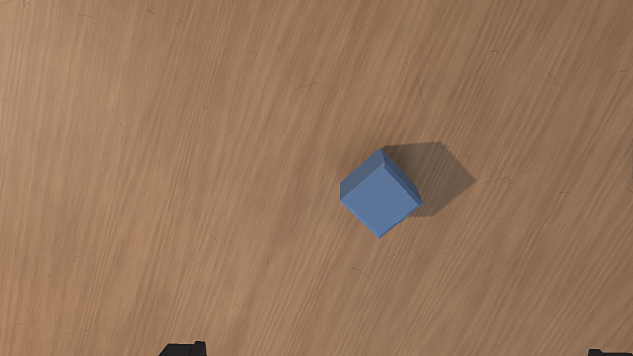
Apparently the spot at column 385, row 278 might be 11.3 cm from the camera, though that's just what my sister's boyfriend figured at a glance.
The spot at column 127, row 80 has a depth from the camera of 18.6 cm.
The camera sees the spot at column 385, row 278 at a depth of 21 cm.
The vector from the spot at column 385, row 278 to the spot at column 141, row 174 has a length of 11 cm.
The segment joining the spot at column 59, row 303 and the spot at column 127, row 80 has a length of 10.9 cm.
